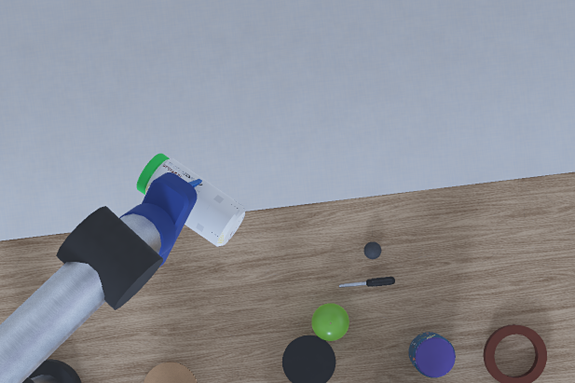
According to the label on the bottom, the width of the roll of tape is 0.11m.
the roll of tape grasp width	0.11m
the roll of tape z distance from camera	1.77m
